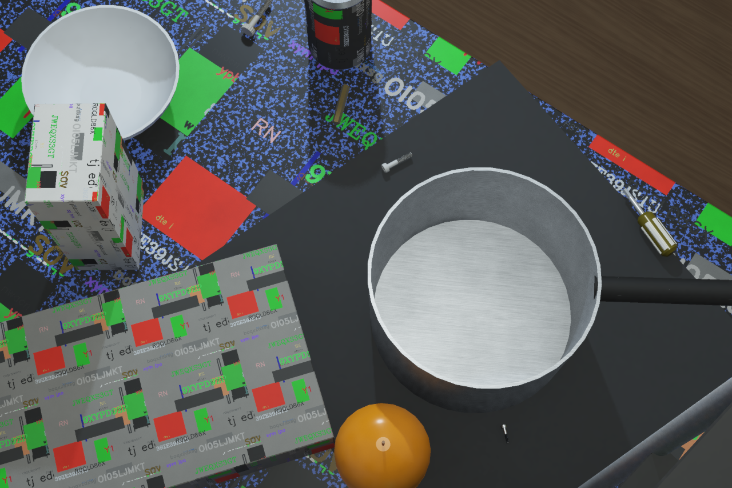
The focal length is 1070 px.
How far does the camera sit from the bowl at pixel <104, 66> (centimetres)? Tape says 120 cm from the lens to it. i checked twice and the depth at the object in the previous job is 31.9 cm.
120
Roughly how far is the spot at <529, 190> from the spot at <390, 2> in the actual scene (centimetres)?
118.2
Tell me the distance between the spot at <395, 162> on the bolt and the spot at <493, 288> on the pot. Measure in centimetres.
17.4
